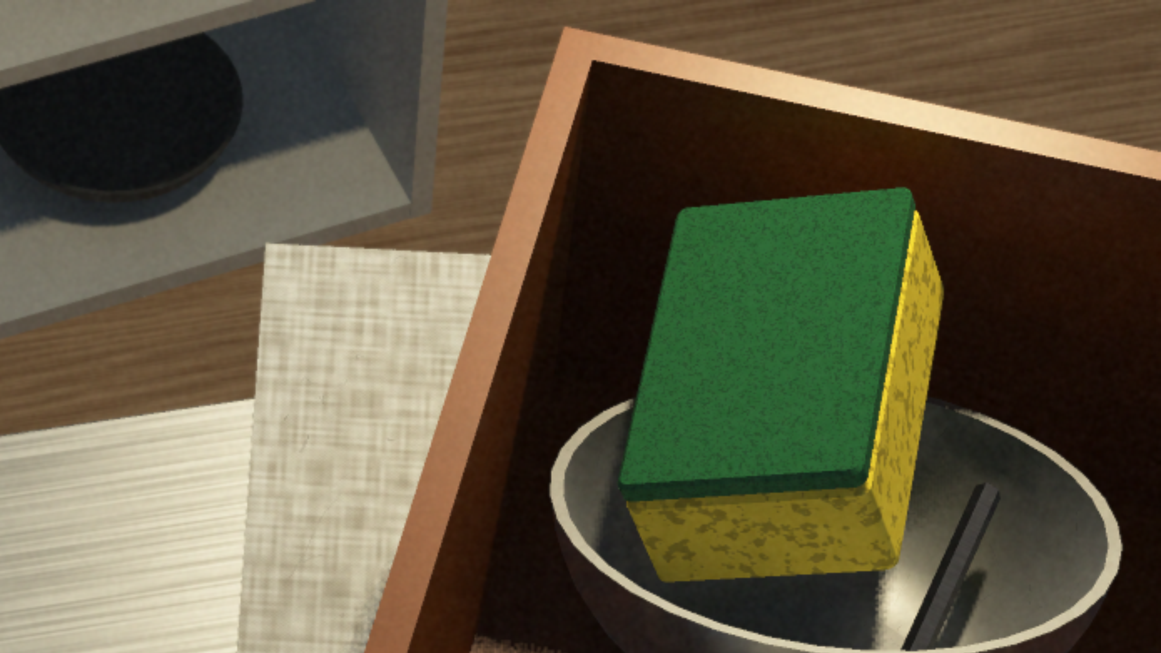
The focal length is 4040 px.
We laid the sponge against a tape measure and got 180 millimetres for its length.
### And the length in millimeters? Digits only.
180

